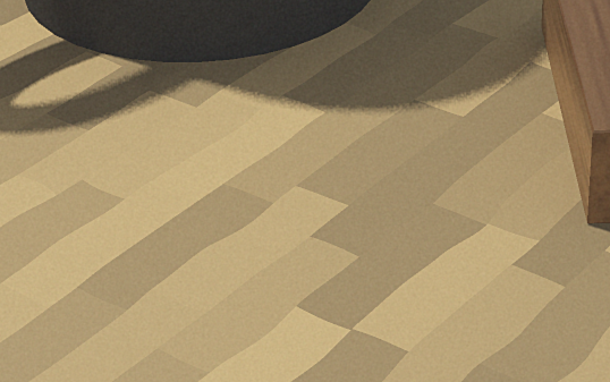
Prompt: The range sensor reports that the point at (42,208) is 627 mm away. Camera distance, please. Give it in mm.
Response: 627 mm.

